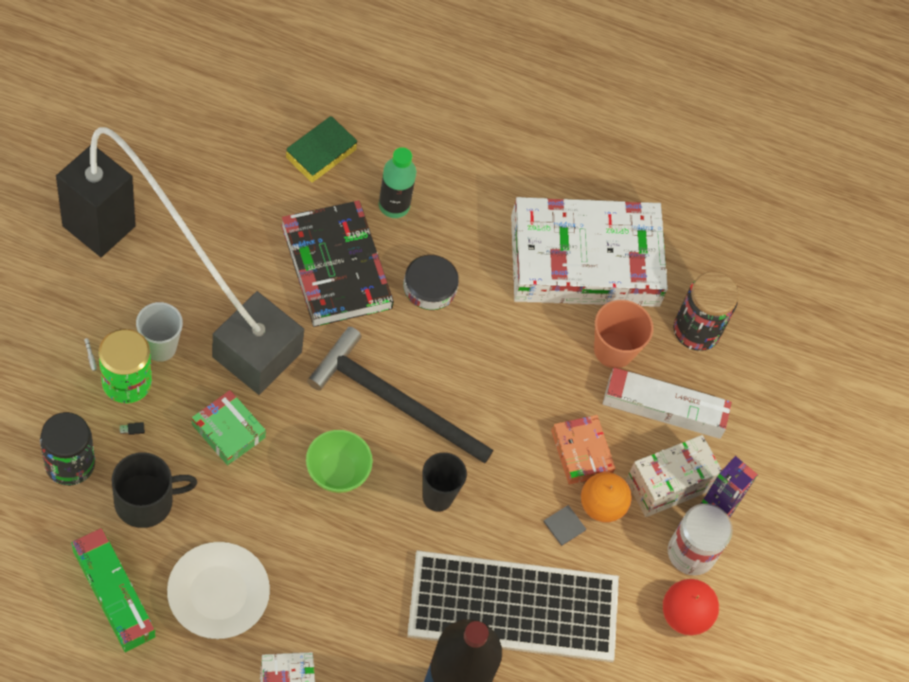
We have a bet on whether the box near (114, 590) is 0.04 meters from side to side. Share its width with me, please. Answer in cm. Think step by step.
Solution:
Depth ≈ 275.2 cm
Endpoints: (96, 598), (129, 581)
Apparent span = sqrt((129 - 96)^2 + (598 - 581)^2) = 37 px
Focal length ≈ 1950 px
Physical span = depth * apparent span / focal length = 275.2 * 37 / 1950 = 5.2 cm
